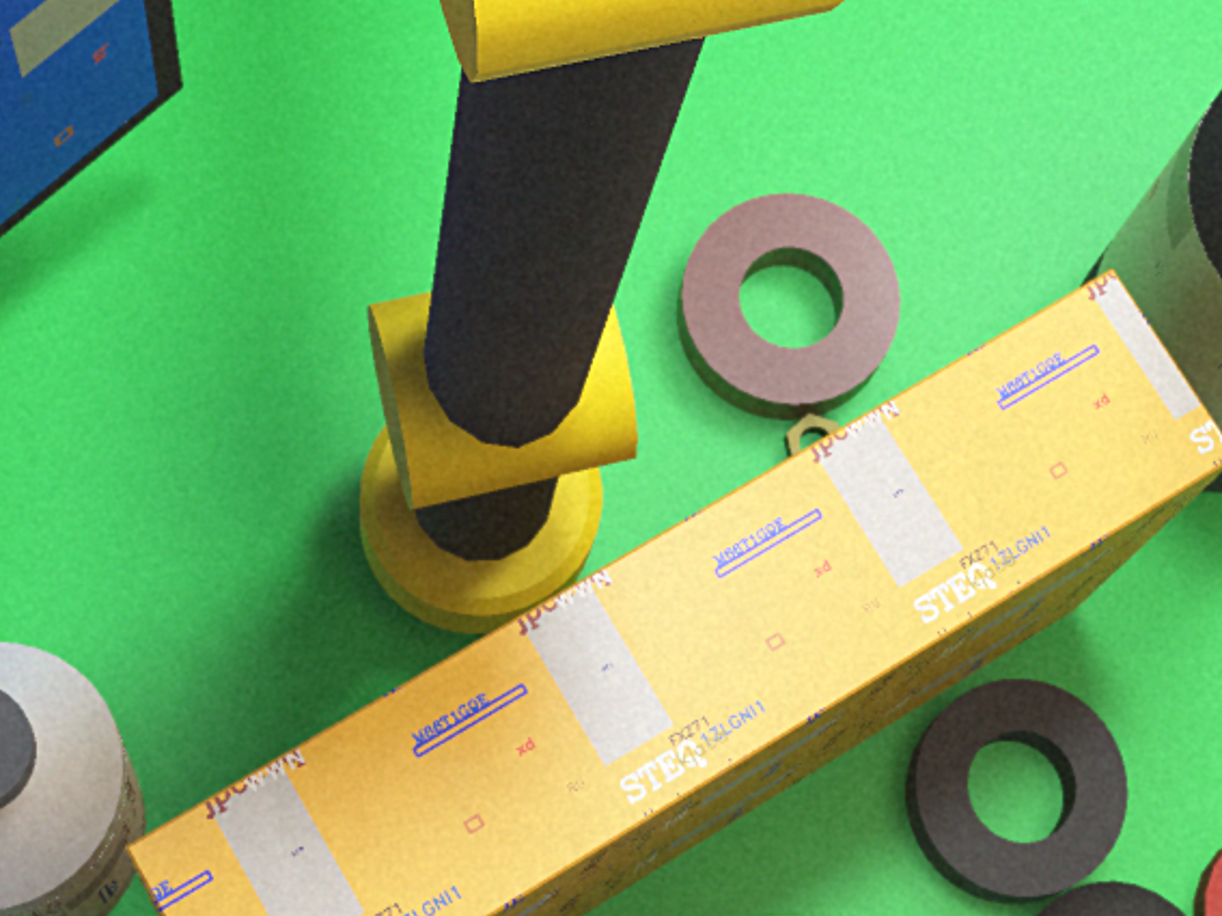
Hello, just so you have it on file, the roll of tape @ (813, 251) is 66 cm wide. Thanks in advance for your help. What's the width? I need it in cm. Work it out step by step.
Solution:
66 cm can't be right, so I'll go by the picture.
Depth ≈ 95.9 cm
Edge pixels: (687, 262), (886, 350)
Size in the image = √((886 - 687)² + (350 - 262)²) = 218 px
Focal length ≈ 3170 px
True size = depth · size in the image / focal length = 95.9 · 218 / 3170 = 6.6 cm
